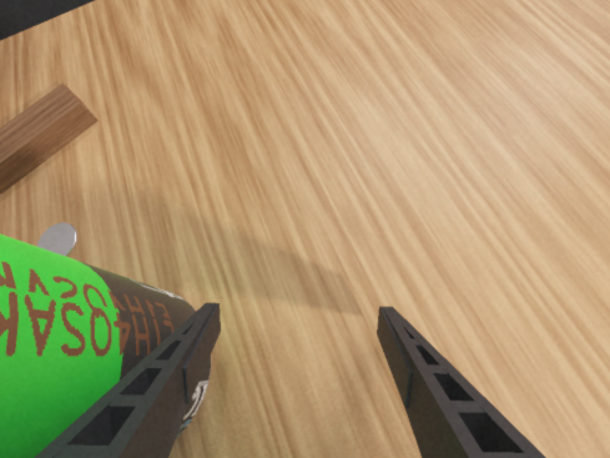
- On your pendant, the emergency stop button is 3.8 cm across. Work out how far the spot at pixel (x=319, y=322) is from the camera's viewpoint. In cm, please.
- About 13.7 cm.
